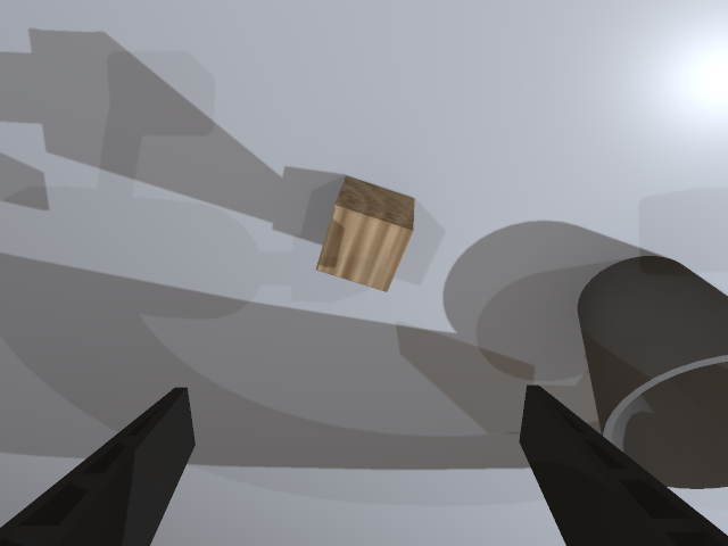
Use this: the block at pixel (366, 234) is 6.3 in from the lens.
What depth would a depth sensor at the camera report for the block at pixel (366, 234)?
6.3 in
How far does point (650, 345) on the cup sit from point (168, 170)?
7.8 in
